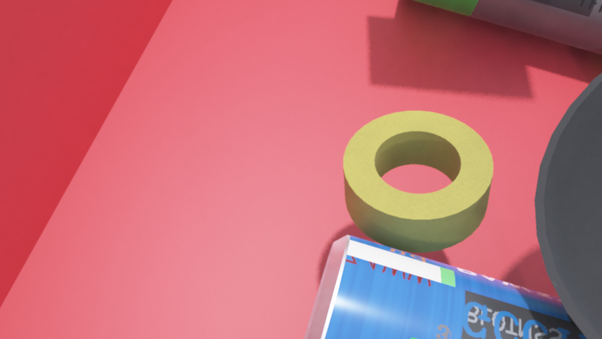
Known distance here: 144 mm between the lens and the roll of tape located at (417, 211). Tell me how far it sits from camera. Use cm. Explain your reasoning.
Distance from the camera ≈ 14.4 cm (your figure)
There's nothing to calculate: the depth is 14.4 cm.
